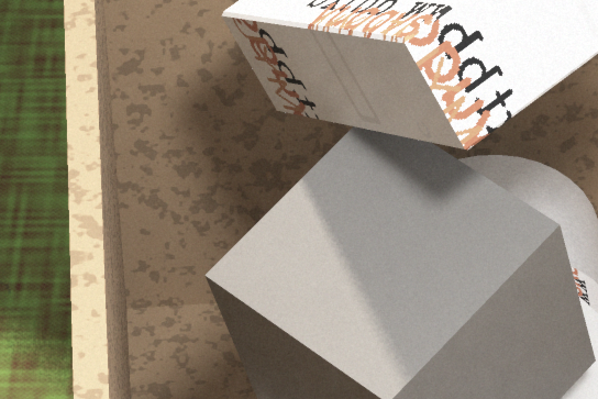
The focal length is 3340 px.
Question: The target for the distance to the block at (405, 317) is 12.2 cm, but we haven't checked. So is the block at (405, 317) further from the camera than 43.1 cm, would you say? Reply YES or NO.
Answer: YES.

